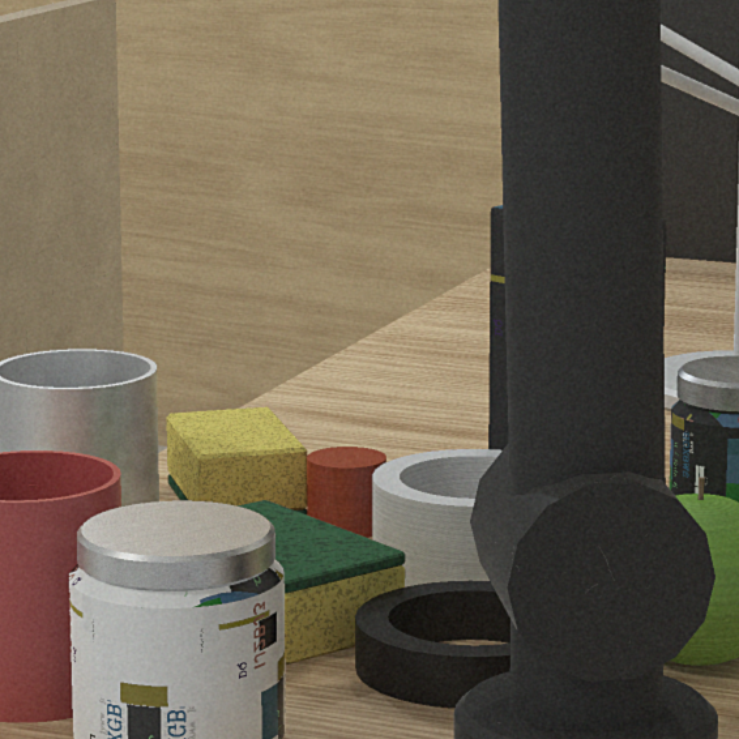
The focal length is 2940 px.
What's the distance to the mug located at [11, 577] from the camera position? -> About 123.9 centimetres.
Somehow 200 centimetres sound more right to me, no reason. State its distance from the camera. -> About 123.9 centimetres.
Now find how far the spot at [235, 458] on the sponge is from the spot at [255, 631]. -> About 34.1 centimetres.
